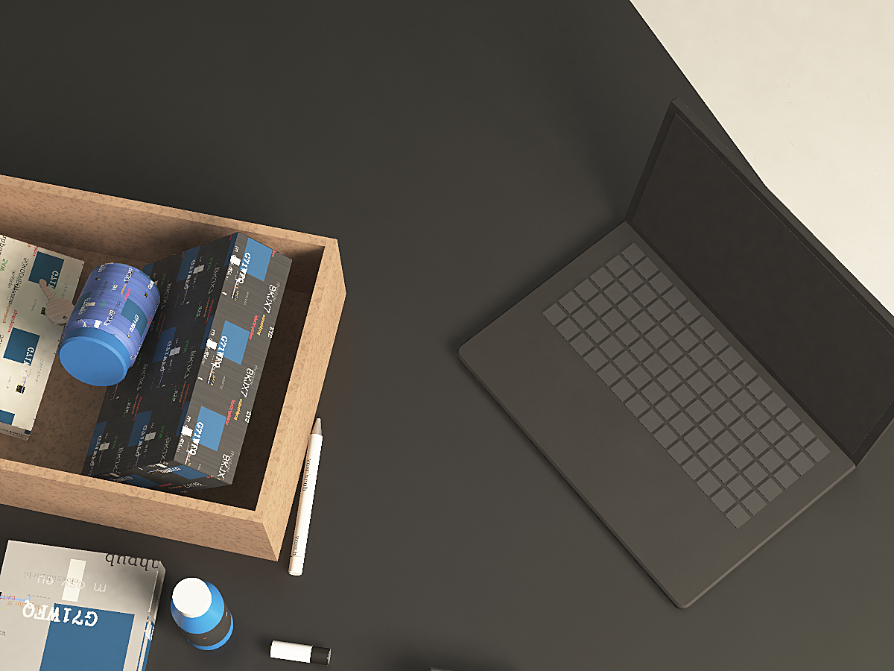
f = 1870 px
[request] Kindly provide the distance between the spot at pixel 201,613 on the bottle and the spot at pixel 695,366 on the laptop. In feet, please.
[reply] 1.6
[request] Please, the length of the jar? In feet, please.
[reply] 0.4
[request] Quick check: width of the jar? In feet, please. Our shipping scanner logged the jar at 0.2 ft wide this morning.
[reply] 0.2
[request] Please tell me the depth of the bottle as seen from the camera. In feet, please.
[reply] 4.8
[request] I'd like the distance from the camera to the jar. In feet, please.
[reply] 4.9
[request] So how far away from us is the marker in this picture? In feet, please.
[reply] 5.2
